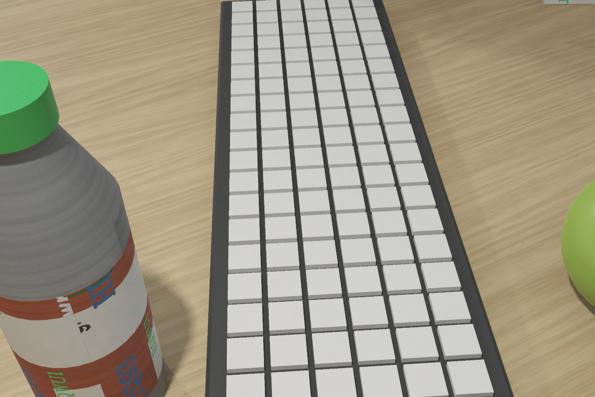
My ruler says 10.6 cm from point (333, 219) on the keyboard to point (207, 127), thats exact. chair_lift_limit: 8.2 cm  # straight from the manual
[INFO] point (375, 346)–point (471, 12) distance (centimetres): 29.2
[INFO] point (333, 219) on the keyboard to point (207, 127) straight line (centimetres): 10.6
